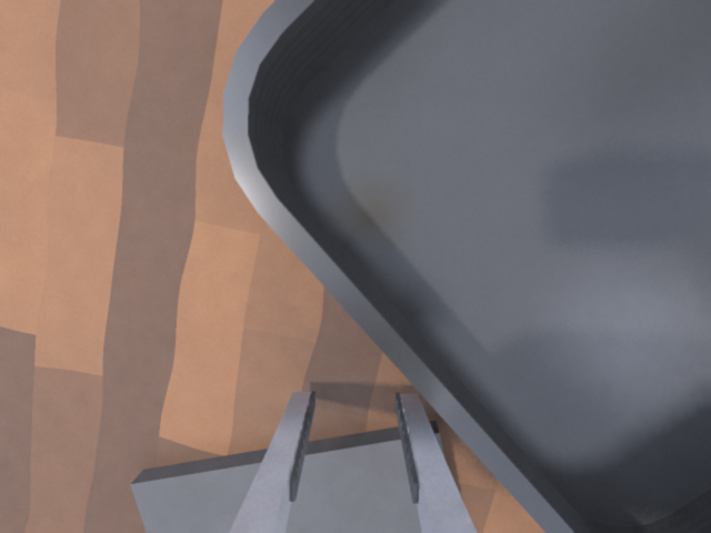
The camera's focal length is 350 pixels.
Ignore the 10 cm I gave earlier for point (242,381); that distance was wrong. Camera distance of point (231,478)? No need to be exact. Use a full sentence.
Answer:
The range from the camera to point (231,478) is 12 cm.
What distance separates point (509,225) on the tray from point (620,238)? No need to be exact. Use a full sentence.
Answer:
The straight-line distance between point (509,225) on the tray and point (620,238) is 3 cm.
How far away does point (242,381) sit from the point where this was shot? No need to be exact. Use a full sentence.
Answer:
Relative to the camera, point (242,381) sits at a depth of 12 cm.
